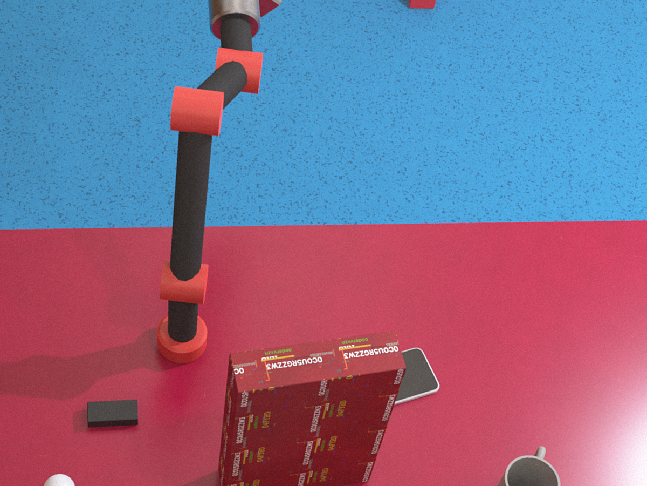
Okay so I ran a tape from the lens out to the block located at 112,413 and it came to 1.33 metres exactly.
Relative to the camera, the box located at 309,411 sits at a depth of 1.16 metres.
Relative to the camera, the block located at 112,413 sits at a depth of 1.33 metres.
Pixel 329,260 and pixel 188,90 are 0.4 metres apart.
